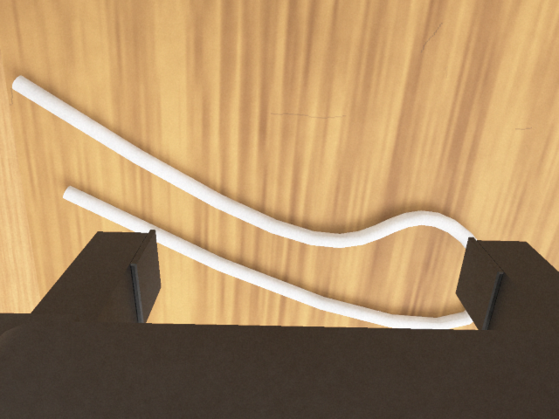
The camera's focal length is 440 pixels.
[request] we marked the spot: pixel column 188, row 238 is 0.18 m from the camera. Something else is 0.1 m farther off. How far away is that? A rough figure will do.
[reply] 0.28 m.
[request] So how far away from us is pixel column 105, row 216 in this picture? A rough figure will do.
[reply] About 0.17 m.
